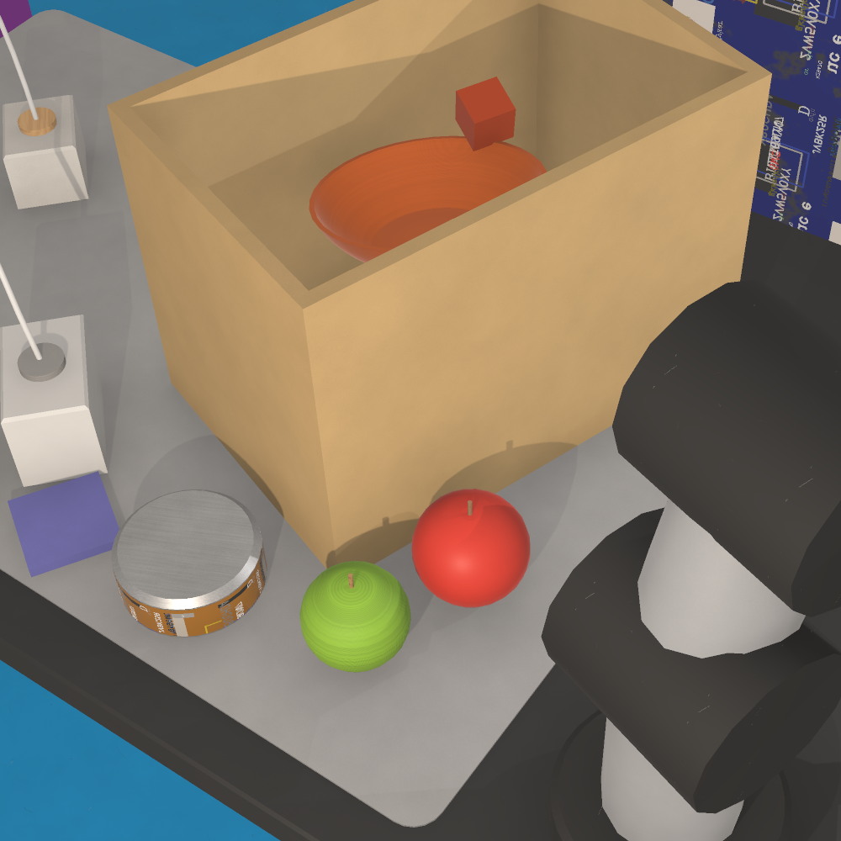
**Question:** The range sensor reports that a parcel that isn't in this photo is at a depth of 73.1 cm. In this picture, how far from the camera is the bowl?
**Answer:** about 95.2 cm

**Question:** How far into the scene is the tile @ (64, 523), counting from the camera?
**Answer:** about 92.4 cm

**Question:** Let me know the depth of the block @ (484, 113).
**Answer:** about 91.7 cm

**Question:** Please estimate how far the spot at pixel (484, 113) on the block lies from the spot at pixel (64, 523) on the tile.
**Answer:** about 34.8 cm

